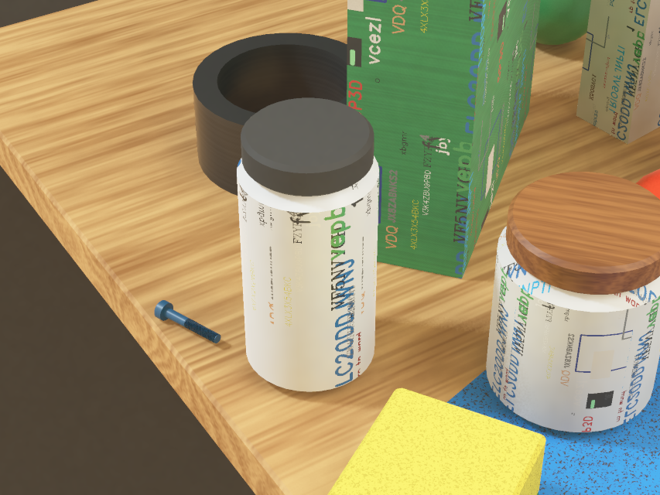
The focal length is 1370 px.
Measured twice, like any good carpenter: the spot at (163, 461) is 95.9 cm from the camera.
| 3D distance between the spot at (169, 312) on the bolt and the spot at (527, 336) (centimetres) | 13.1 |
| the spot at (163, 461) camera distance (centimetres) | 95.9 |
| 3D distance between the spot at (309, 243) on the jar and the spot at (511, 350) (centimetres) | 7.3 |
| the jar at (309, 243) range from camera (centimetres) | 41.1 |
